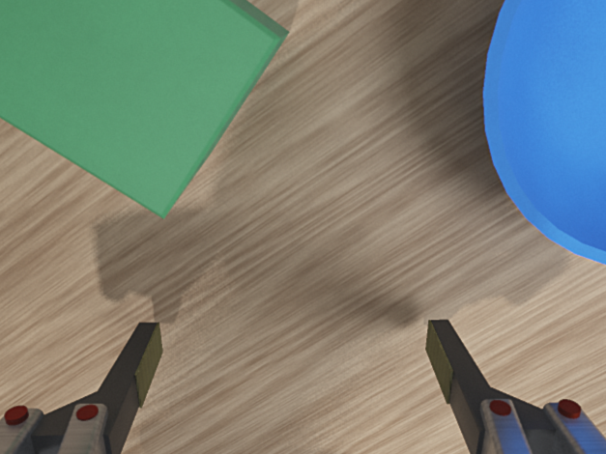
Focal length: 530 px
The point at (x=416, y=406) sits 0.174 m from the camera.
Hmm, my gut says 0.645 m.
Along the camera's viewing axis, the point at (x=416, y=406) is 0.174 m out.
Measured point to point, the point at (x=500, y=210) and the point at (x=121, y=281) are 0.112 m apart.
